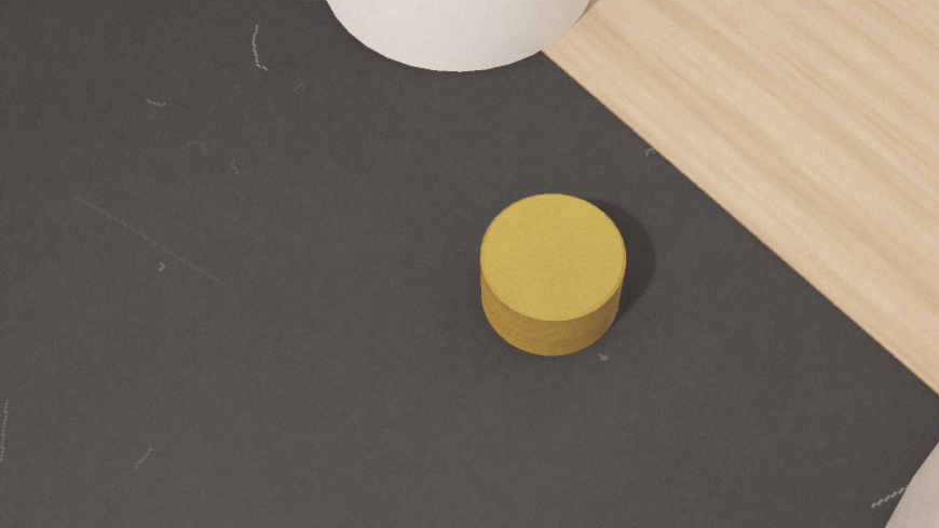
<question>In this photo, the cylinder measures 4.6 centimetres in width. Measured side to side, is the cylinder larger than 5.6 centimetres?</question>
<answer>No.</answer>
